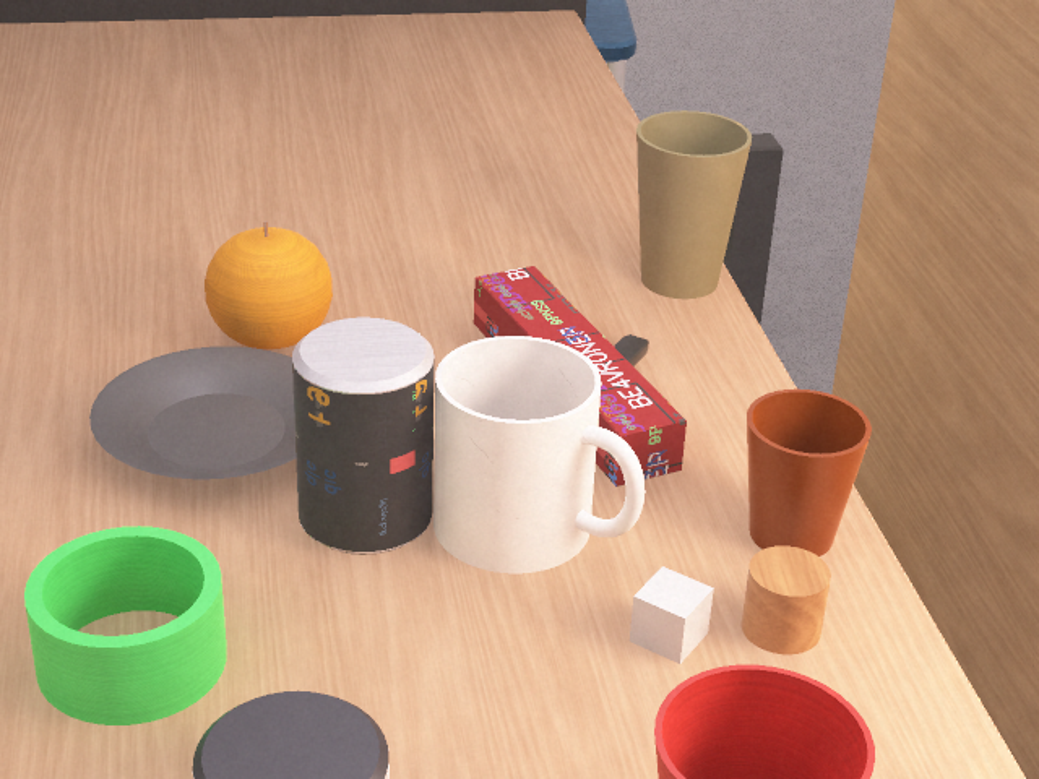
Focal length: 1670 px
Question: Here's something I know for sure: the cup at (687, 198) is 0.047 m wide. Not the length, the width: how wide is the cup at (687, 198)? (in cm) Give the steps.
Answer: Actual size = 4.7 cm (given)
So the width is 4.7 cm.
